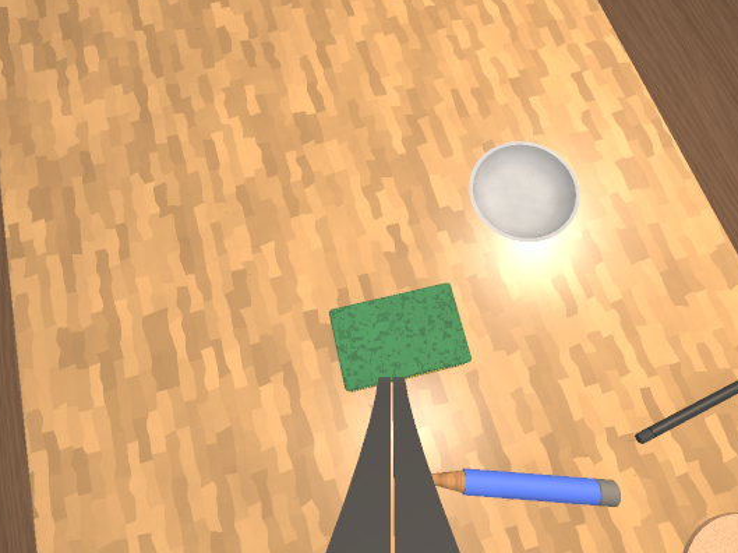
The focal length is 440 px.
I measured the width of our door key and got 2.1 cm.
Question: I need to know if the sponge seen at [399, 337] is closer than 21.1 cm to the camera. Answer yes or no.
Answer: no

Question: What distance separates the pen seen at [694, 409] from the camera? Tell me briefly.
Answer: Around 29.7 cm.

